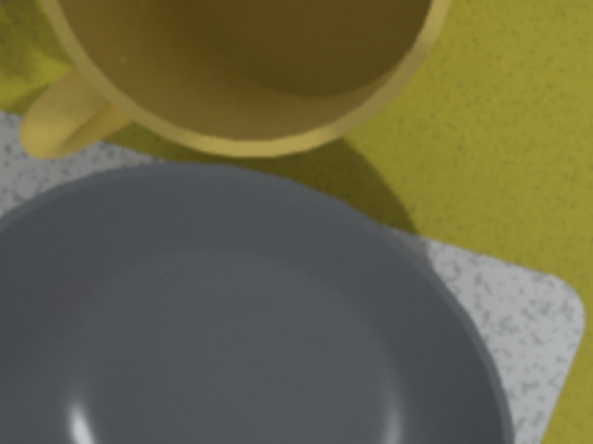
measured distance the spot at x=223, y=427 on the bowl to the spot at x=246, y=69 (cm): 12
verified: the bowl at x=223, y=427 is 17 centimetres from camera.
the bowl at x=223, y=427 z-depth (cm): 17
